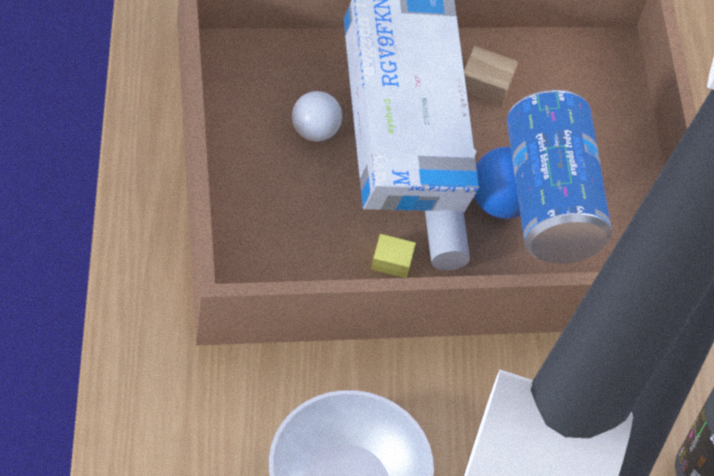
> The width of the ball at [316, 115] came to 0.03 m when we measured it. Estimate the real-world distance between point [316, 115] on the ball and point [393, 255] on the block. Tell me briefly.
Straight line: 0.1 m.
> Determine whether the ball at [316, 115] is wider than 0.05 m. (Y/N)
N
